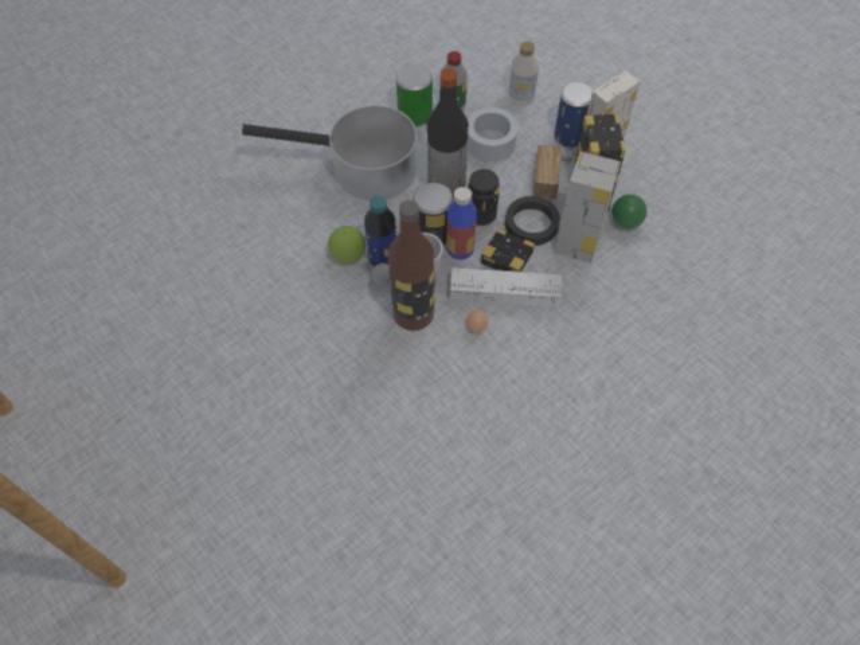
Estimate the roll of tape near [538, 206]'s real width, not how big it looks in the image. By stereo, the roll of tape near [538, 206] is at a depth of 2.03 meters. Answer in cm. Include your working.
Depth = 203.0 cm, as given
Endpoints: (508, 207), (557, 230)
Size in pixels = sqrt((557 - 508)^2 + (230 - 207)^2) = 54 px
Focal length: about 820 px
Physical size = depth * size in pixels / focal length = 203.0 * 54 / 820 = 13.4 cm
